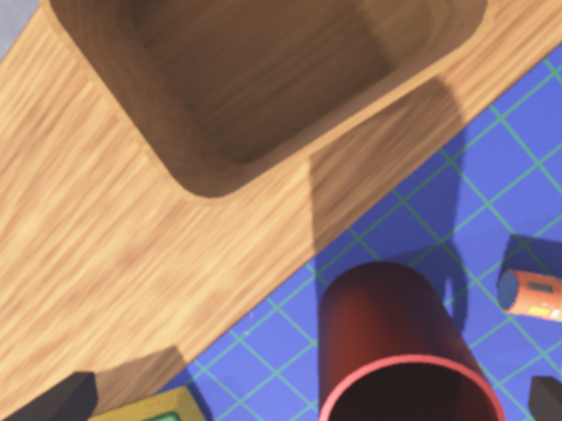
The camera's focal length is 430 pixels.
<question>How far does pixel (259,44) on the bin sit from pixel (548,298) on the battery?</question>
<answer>22.5 cm.</answer>
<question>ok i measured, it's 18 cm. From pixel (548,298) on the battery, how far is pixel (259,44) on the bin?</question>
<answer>18 cm.</answer>
